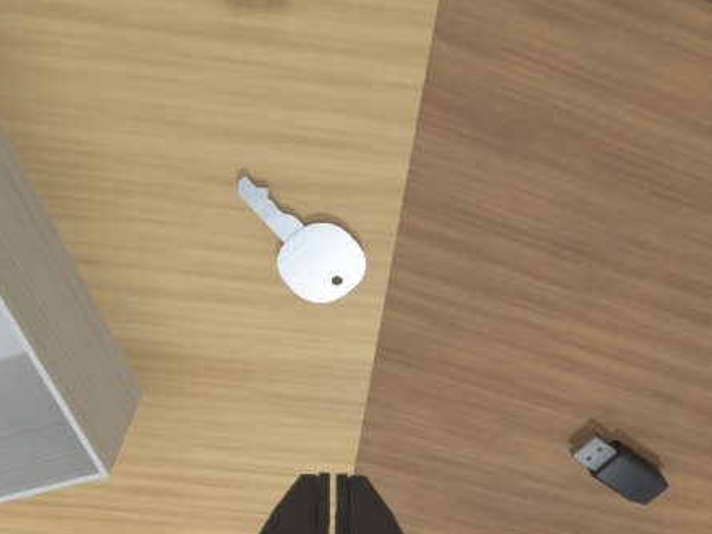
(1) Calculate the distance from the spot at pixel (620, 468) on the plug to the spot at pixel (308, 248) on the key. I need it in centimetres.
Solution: 15 centimetres.
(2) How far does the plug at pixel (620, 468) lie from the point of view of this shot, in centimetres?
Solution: 25 centimetres.
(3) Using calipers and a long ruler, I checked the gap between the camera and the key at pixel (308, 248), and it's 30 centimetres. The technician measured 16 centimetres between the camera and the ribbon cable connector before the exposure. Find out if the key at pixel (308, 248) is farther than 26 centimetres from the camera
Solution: Yes.
